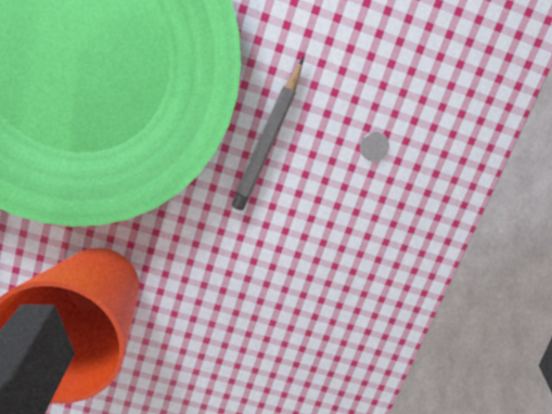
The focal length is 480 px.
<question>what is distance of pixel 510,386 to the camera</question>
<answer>759 mm</answer>
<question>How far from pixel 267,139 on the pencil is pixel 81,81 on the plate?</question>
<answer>132 mm</answer>
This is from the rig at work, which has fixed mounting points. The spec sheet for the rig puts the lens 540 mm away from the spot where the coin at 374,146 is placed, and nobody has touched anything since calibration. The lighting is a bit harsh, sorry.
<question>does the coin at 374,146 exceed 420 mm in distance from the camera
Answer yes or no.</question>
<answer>Yes</answer>
